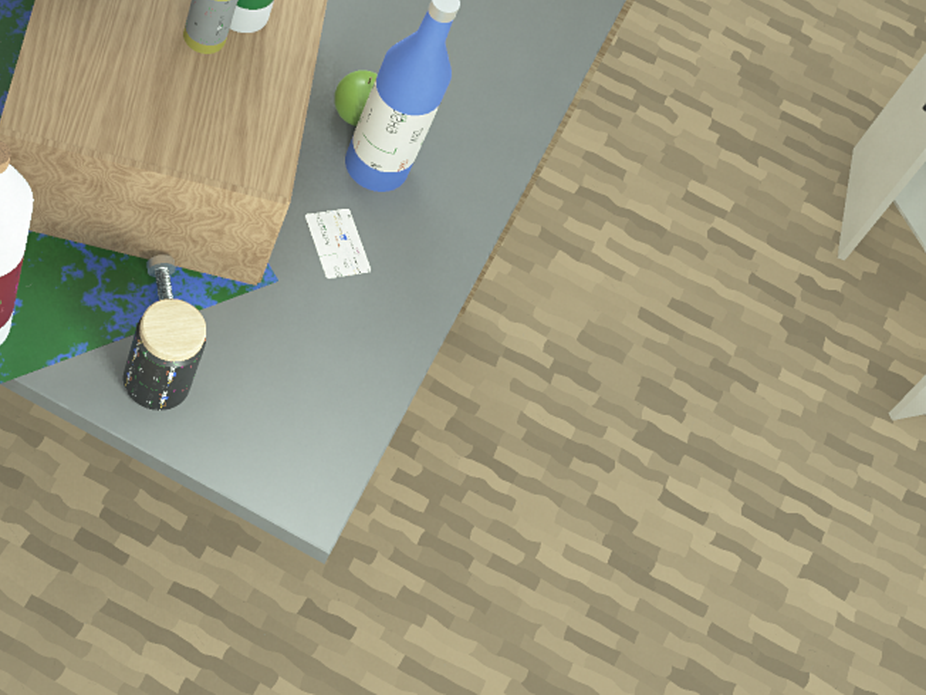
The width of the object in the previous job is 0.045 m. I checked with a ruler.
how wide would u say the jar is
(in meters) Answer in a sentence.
In reality, the jar is 0.07 m wide.
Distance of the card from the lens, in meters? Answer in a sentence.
The card has a depth from the camera of 2.3 m.
